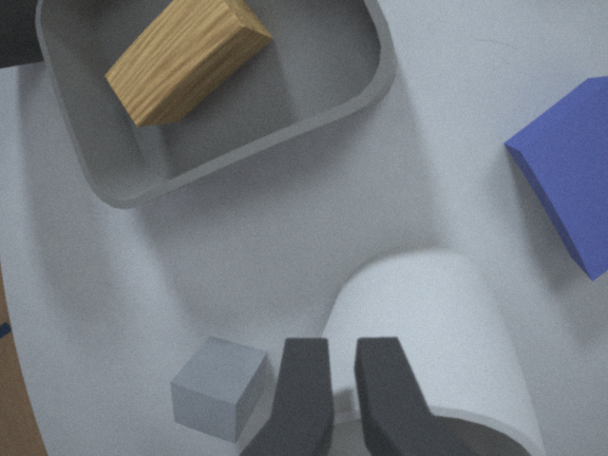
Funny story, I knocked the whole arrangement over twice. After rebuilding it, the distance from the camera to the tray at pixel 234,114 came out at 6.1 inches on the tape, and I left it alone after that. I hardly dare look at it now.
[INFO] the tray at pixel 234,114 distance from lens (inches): 6.1
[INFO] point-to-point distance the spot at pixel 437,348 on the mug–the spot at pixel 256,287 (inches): 4.2
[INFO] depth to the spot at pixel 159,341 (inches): 8.2
